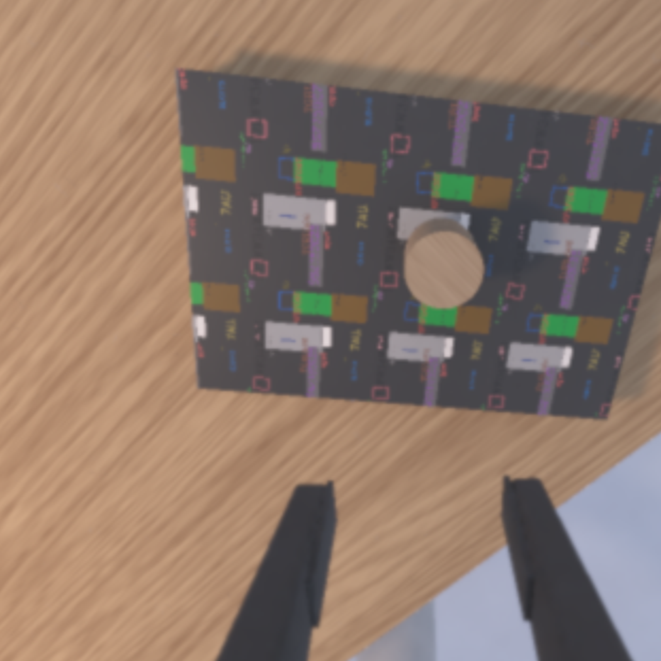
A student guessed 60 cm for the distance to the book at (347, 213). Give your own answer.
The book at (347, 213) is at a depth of 23 cm.
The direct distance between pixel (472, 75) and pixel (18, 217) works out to 20 cm.
